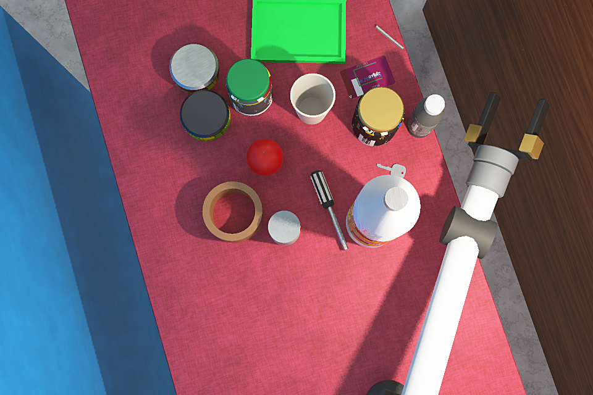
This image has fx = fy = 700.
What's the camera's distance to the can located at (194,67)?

1.209 m

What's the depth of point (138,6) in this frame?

1.261 m

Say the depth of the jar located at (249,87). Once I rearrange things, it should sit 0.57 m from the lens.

1.134 m

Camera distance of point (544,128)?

1.549 m

